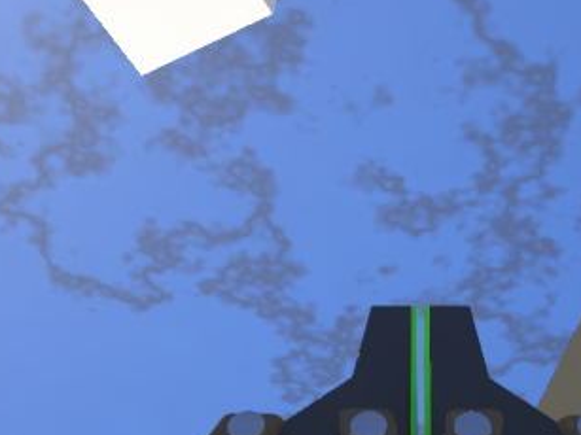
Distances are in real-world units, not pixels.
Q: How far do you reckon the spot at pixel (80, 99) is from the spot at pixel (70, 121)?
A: 13mm
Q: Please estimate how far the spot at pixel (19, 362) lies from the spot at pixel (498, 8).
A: 315mm
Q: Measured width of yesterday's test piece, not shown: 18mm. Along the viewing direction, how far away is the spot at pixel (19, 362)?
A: 492mm
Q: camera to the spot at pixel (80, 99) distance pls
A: 381mm
